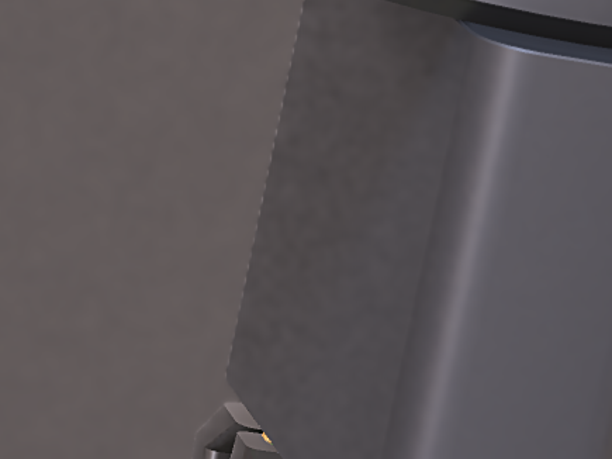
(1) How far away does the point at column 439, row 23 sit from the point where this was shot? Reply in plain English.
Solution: The depth is 24.2 inches.
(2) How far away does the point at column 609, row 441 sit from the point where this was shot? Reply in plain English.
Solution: Approximately 24 inches.
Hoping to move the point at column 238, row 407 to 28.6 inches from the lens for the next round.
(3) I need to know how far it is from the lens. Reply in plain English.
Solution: 27.4 inches.
